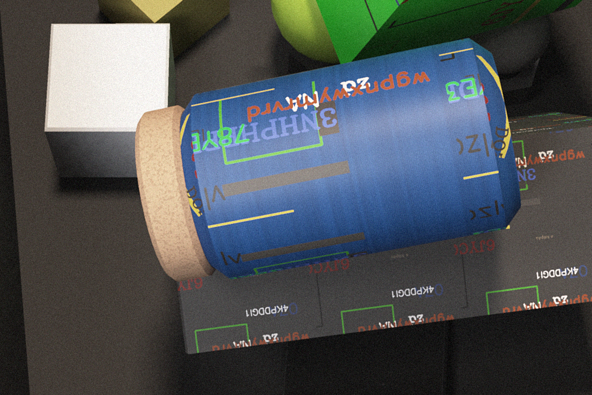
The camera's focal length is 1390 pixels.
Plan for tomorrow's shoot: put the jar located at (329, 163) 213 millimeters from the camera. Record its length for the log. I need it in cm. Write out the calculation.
Distance ≈ 43.5 cm
Edges: (141, 197), (509, 129)
Apparent span = √((509 - 141)² + (197 - 129)²) = 374 px
True span = distance · apparent span / focal length = 43.5 · 374 / 1390 = 11.7 cm
